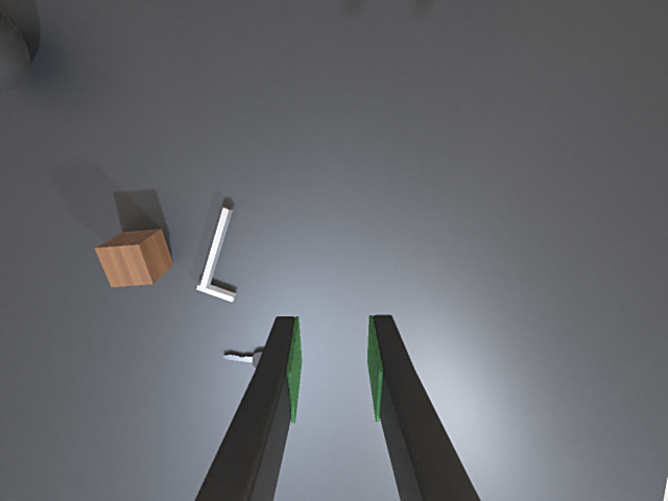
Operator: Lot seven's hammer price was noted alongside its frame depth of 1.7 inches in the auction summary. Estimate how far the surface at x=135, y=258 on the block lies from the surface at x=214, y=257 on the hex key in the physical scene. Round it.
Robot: It's about 2 inches.
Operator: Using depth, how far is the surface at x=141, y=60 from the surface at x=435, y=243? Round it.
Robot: Somewhere around 8 inches.
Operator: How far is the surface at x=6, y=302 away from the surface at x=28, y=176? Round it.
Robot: Roughly 4 inches.
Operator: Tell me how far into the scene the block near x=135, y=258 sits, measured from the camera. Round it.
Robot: 8 inches.
